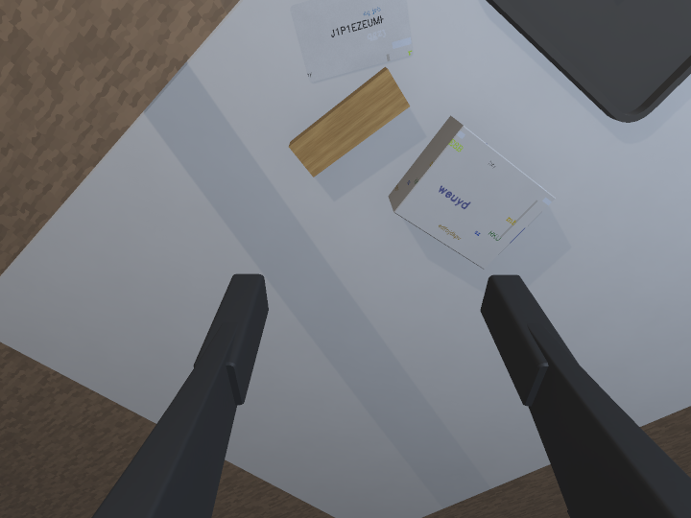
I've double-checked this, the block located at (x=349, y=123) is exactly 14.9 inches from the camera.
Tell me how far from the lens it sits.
14.9 inches
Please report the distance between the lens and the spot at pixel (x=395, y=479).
30.5 inches
